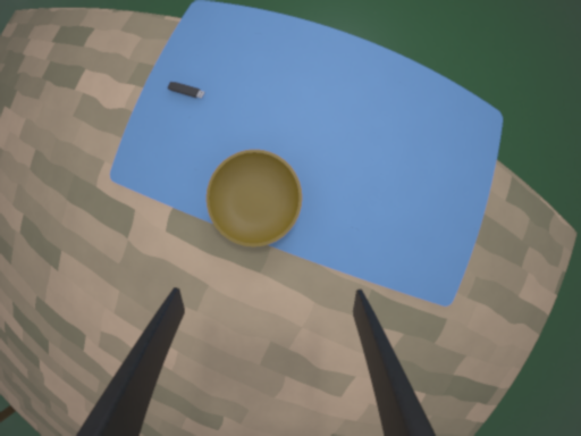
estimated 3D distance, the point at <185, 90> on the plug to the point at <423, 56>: 112.2 cm
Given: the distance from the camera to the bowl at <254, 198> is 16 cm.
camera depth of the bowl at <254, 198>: 16 cm
